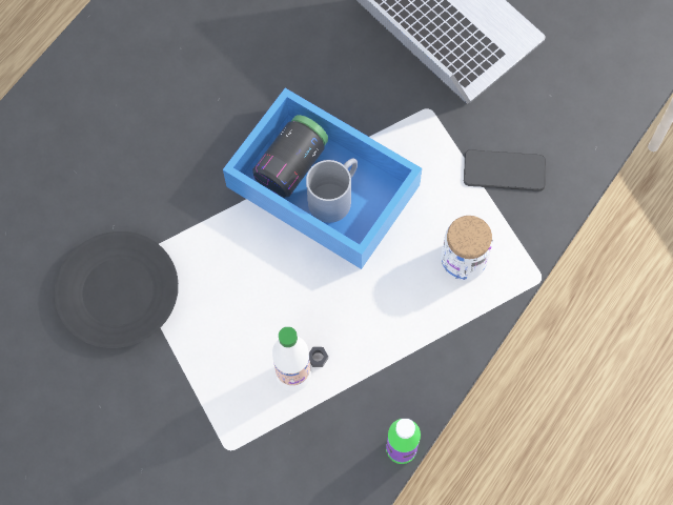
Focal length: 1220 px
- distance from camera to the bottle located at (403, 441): 1.96 meters
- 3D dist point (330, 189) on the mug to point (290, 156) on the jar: 0.11 meters
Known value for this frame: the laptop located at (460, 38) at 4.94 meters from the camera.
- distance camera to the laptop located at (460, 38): 4.94 meters
